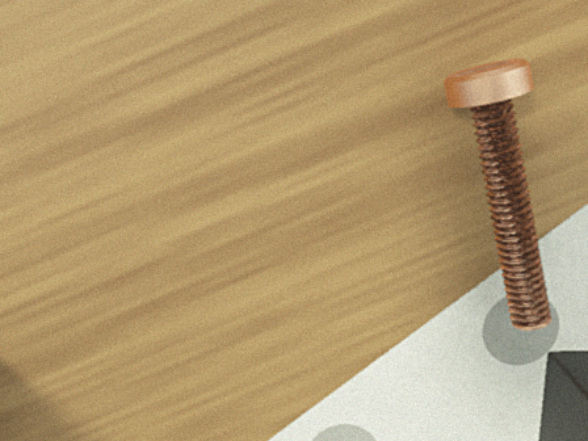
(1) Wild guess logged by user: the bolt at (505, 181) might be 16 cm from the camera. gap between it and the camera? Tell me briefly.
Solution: Roughly 9.9 cm from the viewpoint.
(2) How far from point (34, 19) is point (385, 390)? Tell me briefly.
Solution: Just about 7.6 cm.
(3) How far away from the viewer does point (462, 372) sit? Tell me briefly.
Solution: 11.4 cm, roughly.
